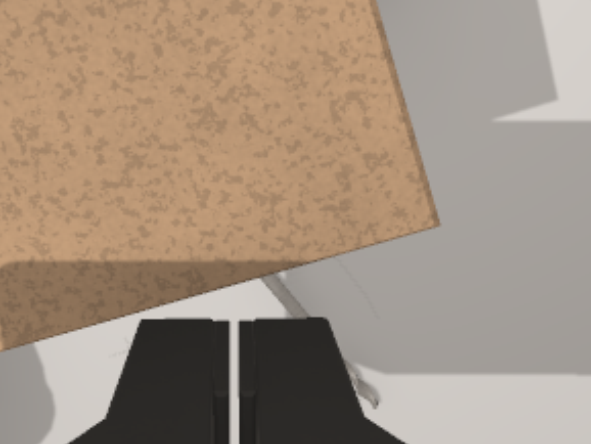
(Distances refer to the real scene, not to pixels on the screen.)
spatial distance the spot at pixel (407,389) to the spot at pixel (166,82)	151 millimetres
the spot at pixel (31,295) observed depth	105 millimetres
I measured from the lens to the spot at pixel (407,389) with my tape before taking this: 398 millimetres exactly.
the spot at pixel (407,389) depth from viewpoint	398 millimetres
